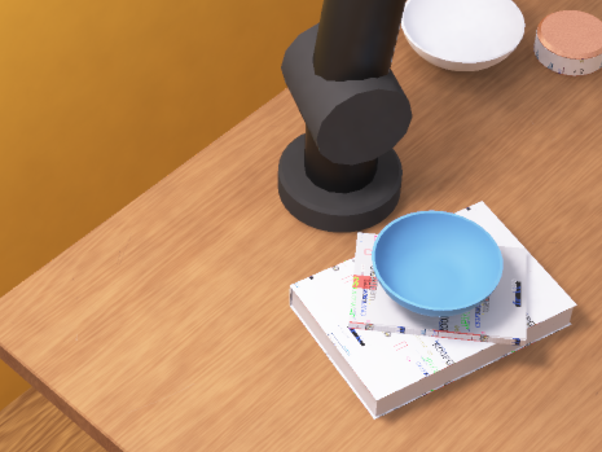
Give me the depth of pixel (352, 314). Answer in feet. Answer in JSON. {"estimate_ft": 4.8}
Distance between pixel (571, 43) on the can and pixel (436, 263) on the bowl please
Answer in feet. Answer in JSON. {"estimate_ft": 1.3}
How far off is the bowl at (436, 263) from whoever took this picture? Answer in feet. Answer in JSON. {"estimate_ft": 5}
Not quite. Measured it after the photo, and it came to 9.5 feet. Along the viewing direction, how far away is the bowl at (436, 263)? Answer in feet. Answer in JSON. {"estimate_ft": 9.5}
